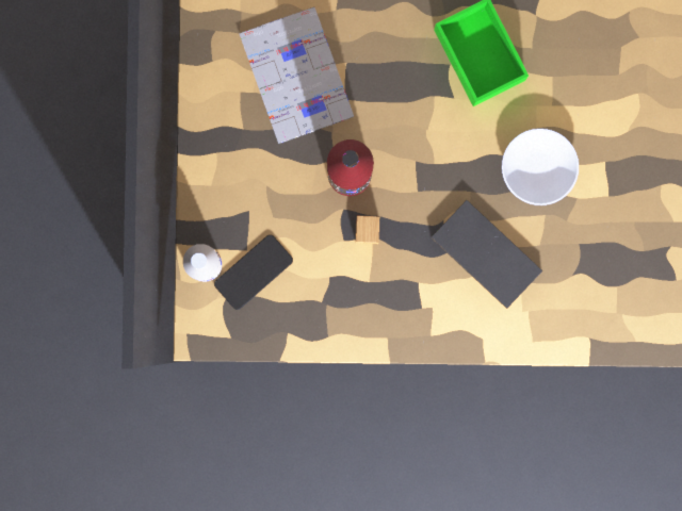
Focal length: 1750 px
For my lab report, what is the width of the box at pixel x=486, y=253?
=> 0.1 m.
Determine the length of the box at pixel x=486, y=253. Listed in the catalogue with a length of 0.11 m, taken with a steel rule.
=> 0.11 m.
